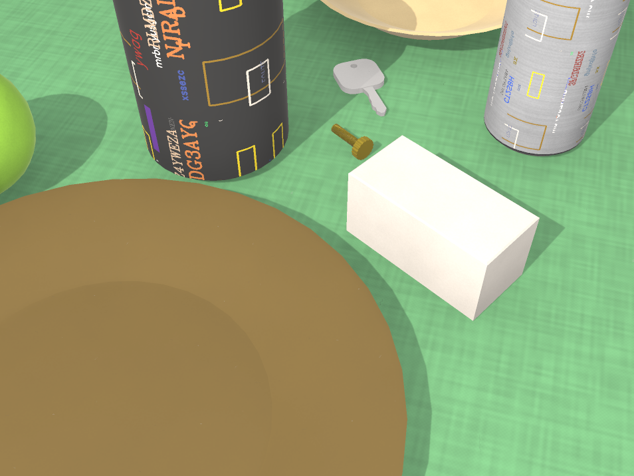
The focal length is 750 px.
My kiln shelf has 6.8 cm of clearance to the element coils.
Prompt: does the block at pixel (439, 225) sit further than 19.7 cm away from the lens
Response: yes

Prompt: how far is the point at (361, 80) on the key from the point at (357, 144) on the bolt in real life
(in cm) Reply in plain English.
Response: Close to 6.3 cm.

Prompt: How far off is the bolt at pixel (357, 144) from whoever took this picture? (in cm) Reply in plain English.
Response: The bolt at pixel (357, 144) sits about 37.7 cm away.

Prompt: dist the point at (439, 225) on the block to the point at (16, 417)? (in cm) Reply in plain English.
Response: 18.1 cm or so.

